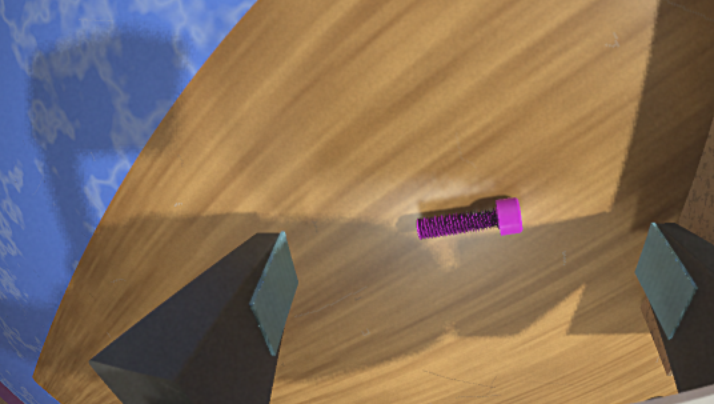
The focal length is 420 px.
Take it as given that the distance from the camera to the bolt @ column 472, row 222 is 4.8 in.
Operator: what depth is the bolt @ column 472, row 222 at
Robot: 4.8 in
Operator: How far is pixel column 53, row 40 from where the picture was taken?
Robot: 5.1 in
